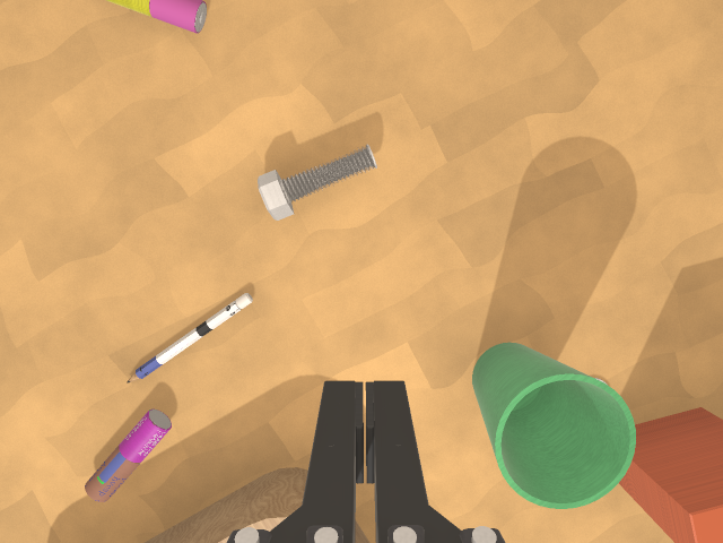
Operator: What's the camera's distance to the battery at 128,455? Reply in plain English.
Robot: The camera is separated from the battery at 128,455 by 34.4 cm.
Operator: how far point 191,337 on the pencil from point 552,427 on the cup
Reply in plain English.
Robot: The straight-line distance between point 191,337 on the pencil and point 552,427 on the cup is 22.9 cm.
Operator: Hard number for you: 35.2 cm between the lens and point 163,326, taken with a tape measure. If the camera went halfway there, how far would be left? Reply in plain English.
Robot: That comes to 17.6 cm.
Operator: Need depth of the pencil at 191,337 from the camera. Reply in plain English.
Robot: The z-distance from the camera to the pencil at 191,337 is 34.6 cm.
